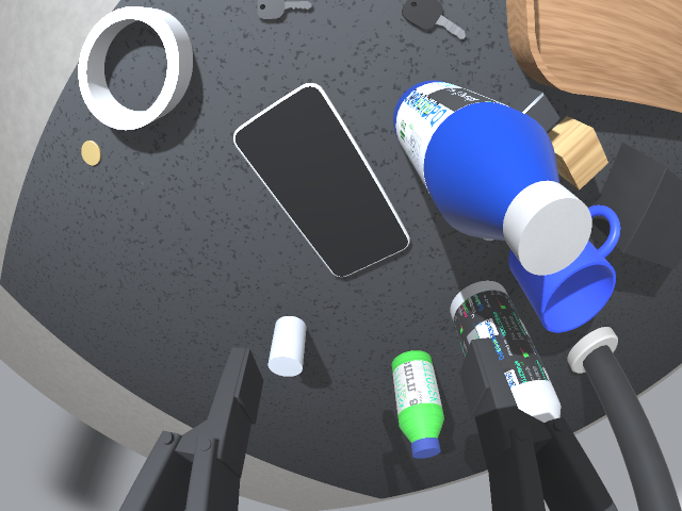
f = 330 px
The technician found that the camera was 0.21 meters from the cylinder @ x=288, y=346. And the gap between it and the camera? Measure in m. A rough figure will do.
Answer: 0.21 meters
